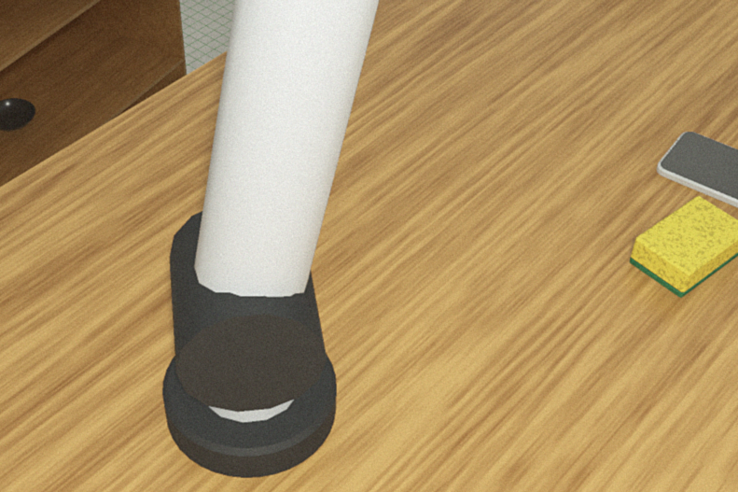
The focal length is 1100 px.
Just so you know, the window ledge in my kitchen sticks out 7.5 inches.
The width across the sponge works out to 2.4 inches.
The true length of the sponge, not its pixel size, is 3.6 inches.
